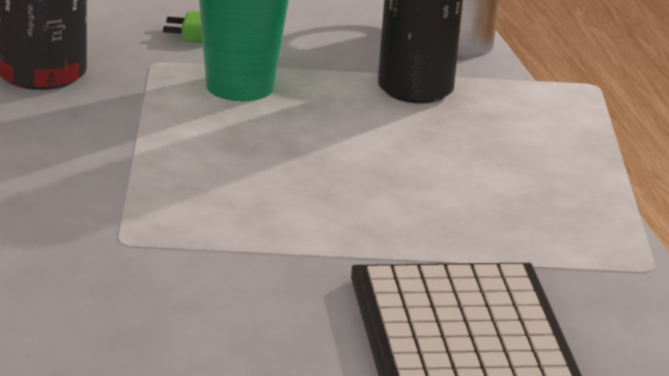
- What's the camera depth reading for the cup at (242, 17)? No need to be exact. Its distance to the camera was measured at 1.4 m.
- 1.4 m
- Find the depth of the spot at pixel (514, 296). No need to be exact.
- 1.2 m
